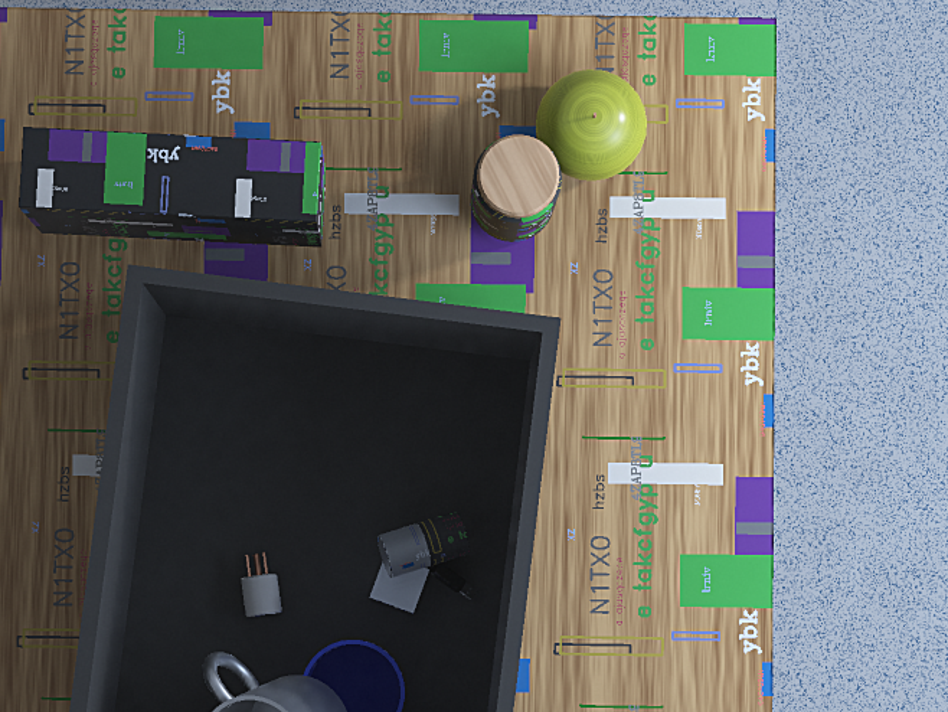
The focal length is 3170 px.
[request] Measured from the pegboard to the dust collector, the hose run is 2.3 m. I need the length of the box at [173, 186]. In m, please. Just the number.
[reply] 0.22
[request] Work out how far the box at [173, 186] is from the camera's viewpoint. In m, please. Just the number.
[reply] 2.26
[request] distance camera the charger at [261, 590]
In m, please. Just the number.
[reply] 2.34
